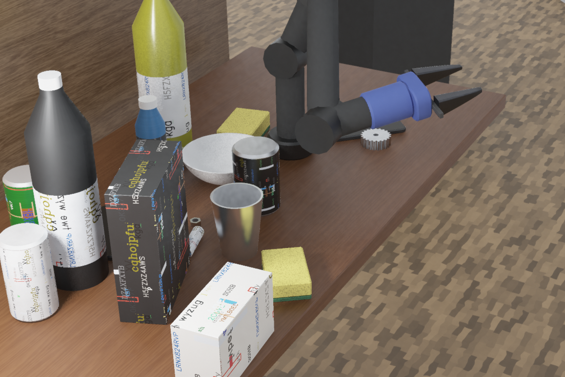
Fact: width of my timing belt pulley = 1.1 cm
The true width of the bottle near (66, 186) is 8.6 cm.
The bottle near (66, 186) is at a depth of 131.9 cm.
